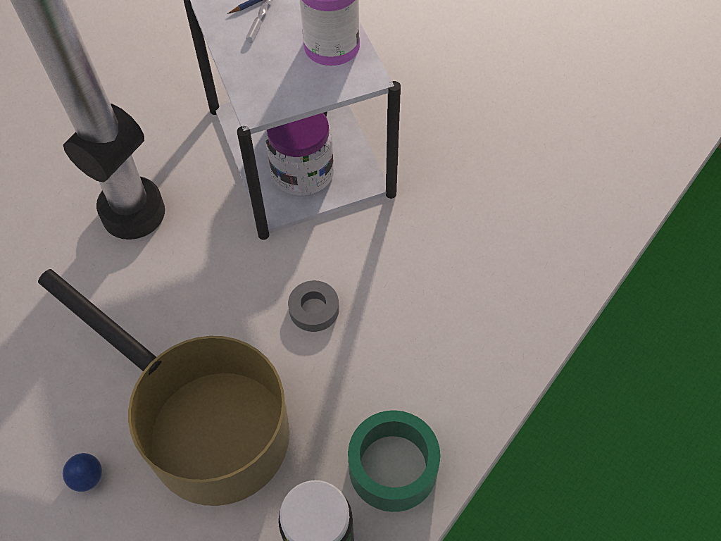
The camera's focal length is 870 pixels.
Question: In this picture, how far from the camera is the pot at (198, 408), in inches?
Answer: About 41.2 in.

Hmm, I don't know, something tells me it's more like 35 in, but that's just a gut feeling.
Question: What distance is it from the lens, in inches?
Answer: About 41.2 in.

